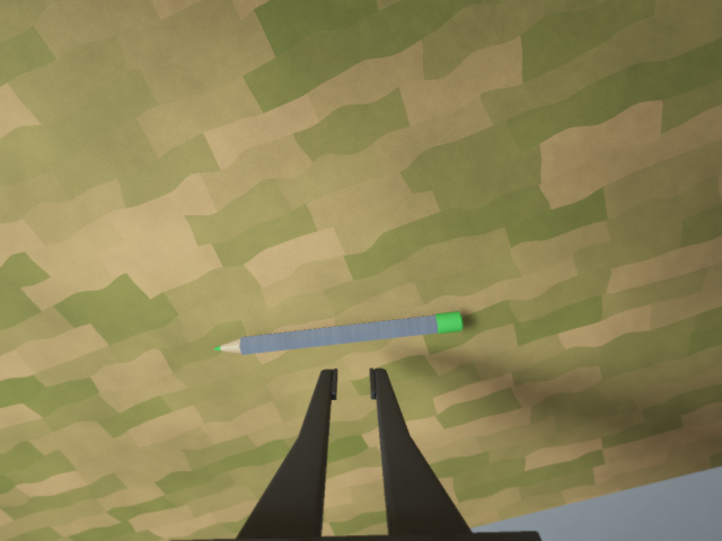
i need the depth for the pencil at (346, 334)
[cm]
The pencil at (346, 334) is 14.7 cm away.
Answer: Using the given value, 14.7 cm.
